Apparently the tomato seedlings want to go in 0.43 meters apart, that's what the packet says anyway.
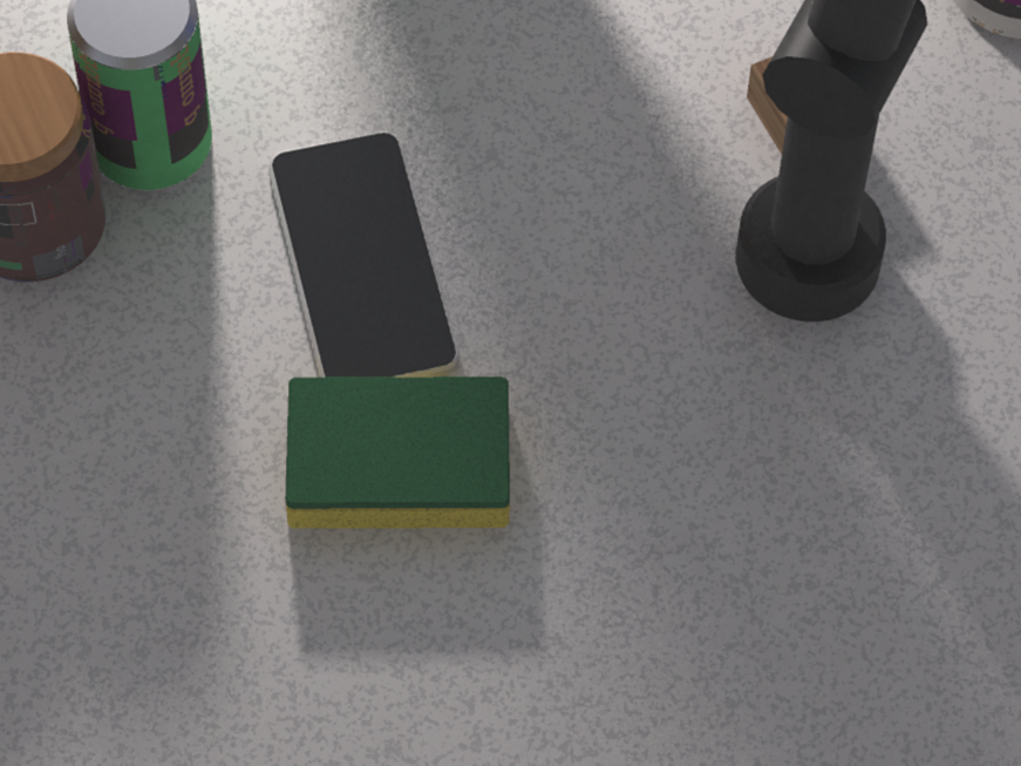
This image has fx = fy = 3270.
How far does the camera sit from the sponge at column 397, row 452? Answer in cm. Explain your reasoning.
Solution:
Actual size ≈ 7.7 cm
Edges: (397, 377), (397, 527)
Size in the image = 527 - 377 = 150 px
Distance from the camera = focal length × actual size / size in the image = 3270 × 7.7 / 150 = 167.9 cm
